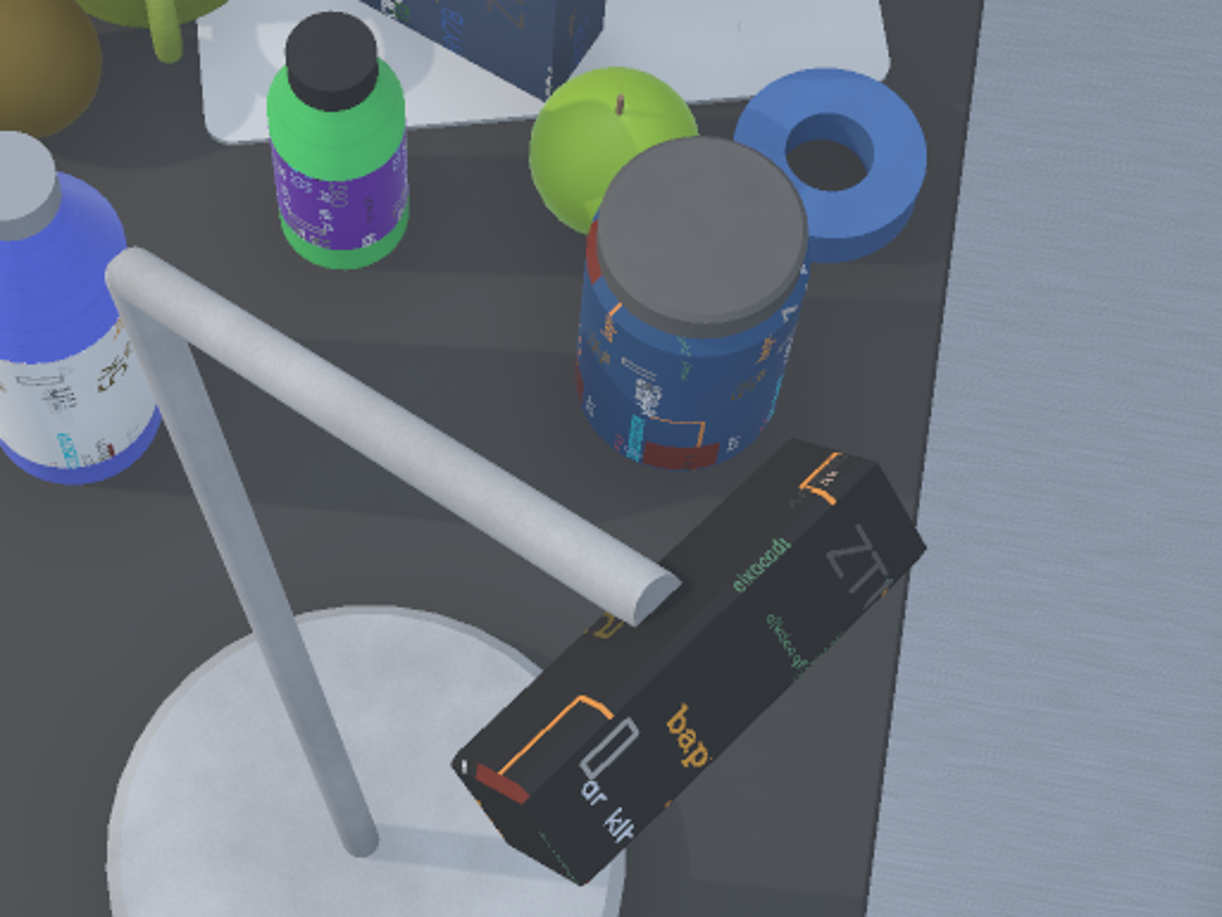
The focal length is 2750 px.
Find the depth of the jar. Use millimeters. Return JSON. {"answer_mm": 850}
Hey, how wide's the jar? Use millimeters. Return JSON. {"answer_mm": 69}
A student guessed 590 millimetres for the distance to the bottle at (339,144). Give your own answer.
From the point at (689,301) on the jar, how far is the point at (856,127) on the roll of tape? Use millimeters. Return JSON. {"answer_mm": 174}
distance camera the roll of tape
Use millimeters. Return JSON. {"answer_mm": 989}
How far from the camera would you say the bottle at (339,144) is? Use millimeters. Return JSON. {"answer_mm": 908}
